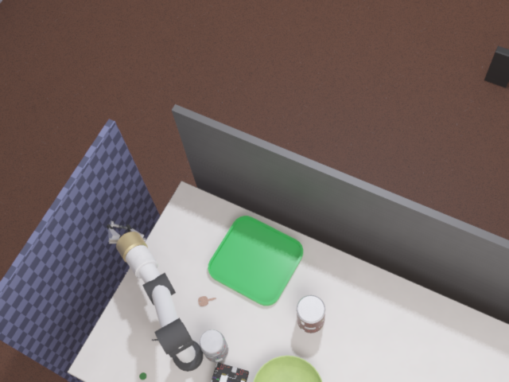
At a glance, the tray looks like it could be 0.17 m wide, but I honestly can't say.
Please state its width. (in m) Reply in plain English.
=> The tray measures 0.22 m across.
